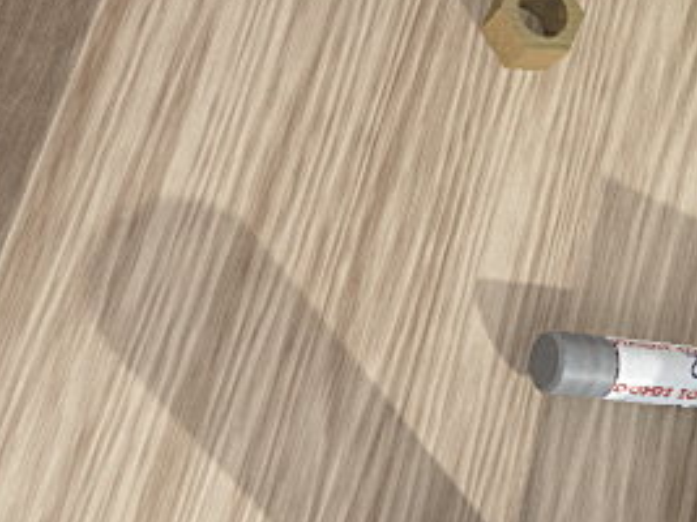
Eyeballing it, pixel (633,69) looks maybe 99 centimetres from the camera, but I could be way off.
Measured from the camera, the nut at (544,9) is 21 centimetres away.
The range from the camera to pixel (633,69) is 22 centimetres.
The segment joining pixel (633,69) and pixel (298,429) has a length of 13 centimetres.
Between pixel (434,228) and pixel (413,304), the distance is 2 centimetres.
